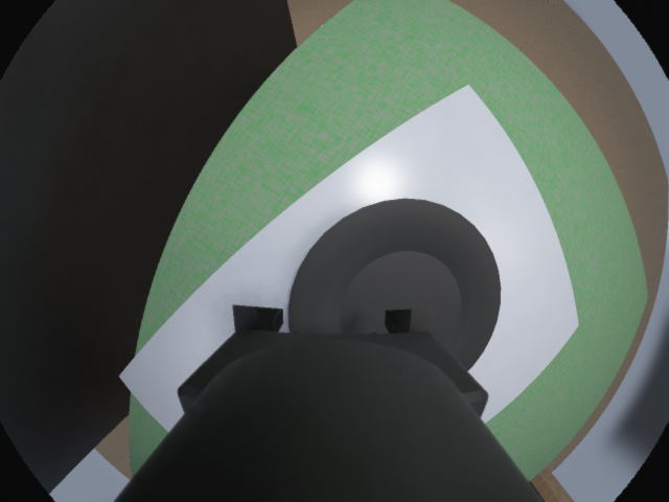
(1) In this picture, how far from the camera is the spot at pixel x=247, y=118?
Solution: 7.9 inches, roughly.
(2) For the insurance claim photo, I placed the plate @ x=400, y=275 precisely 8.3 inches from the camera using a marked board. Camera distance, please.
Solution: It's 8.3 inches away.
